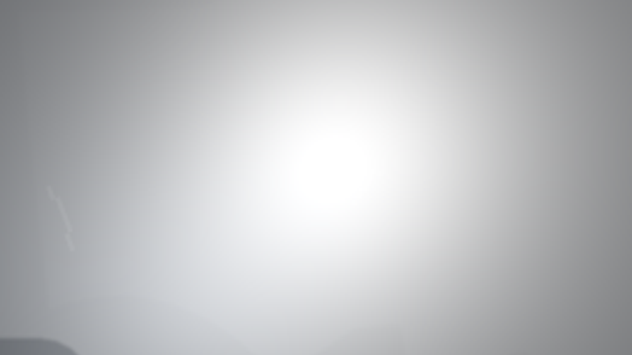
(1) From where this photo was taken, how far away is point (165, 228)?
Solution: 0.13 meters from the camera.
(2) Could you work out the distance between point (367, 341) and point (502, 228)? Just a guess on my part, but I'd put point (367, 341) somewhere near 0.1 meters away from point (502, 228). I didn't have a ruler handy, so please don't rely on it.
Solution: I get 0.03 meters.
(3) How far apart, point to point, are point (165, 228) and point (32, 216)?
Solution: Somewhere around 0.02 meters.
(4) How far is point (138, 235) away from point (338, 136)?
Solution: My estimate is 0.04 meters.
